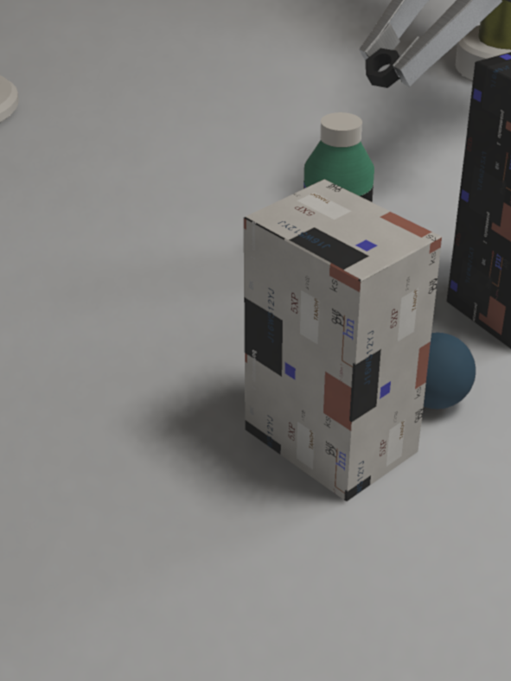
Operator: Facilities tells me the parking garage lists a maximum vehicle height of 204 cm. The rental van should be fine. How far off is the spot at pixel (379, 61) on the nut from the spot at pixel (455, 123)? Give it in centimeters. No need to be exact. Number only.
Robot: 24
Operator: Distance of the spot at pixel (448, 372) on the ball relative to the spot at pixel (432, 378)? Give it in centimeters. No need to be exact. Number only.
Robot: 1
